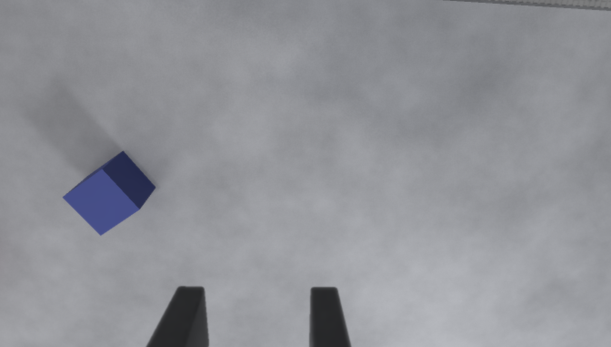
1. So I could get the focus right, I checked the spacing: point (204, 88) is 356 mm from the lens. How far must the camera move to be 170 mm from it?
186 mm
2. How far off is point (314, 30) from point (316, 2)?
around 22 mm
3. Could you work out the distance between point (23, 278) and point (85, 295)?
around 63 mm
